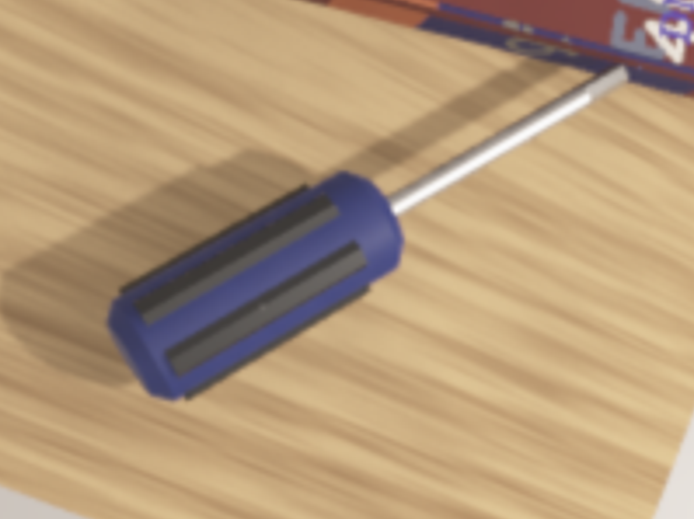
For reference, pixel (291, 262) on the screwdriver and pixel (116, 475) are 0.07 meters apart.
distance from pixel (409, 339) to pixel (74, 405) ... 0.088 meters
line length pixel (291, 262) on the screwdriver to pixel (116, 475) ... 0.07 meters
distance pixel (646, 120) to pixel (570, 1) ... 0.047 meters
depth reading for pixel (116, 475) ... 0.31 meters
